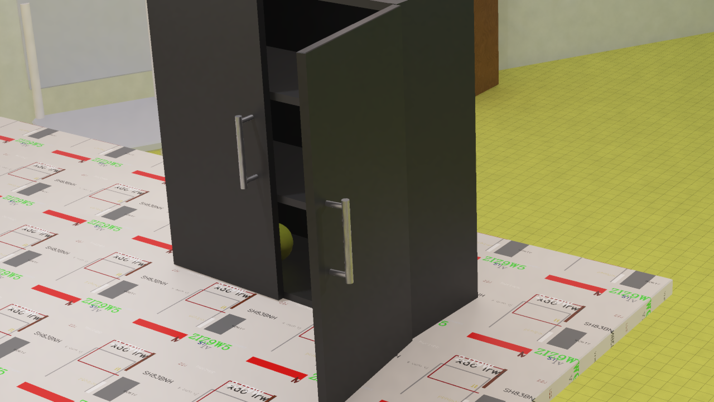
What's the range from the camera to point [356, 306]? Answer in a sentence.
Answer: It's about 2.03 m away.
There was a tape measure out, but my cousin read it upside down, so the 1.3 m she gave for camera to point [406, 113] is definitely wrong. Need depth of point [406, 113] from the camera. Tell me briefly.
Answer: 2.08 m from the camera.
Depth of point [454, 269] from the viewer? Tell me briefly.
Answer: 2.27 m or so.
